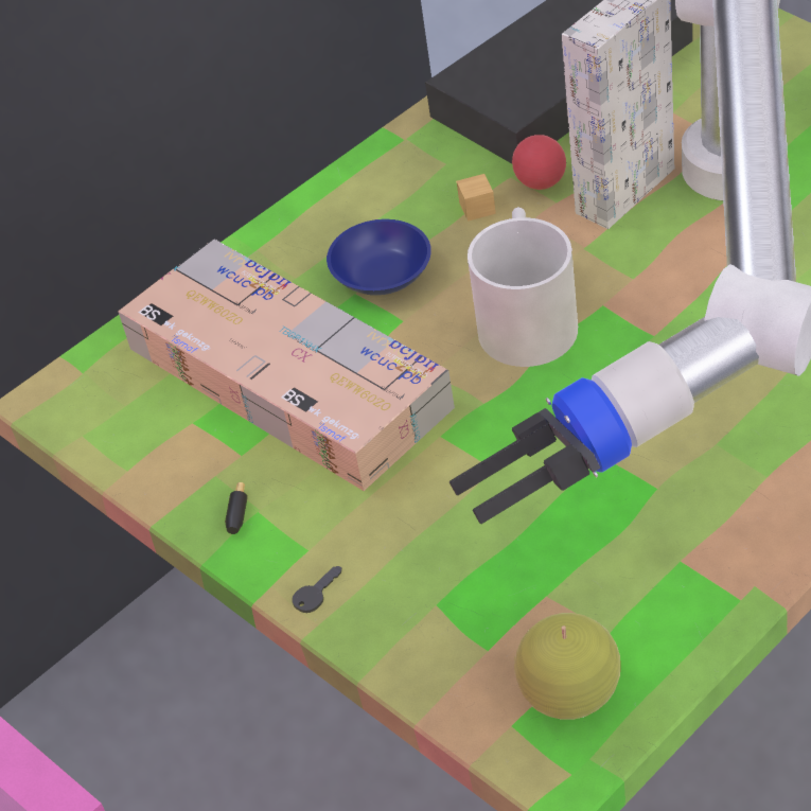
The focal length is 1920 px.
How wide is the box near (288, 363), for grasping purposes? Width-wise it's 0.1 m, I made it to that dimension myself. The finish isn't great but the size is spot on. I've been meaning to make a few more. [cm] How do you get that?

True size = 10.0 cm (as stated)
No estimate is needed, so the answer is 10.0 cm.
